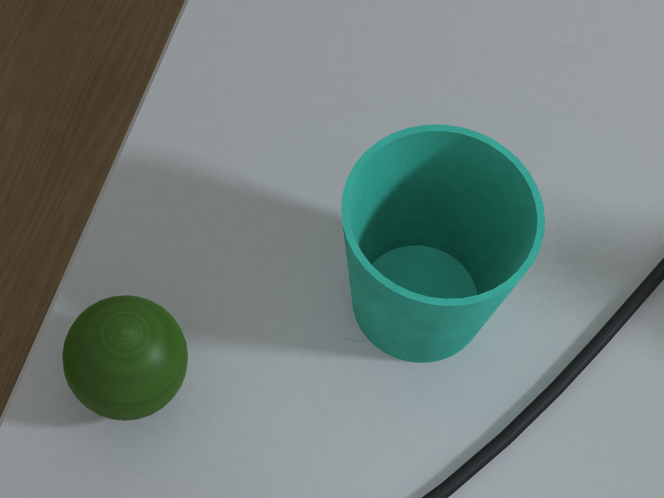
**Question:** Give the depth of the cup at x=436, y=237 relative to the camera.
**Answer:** 88.8cm

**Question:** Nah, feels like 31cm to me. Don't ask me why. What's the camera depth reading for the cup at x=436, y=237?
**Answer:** 88.8cm

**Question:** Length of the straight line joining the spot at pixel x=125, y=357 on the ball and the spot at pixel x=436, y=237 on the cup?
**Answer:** 15.2cm

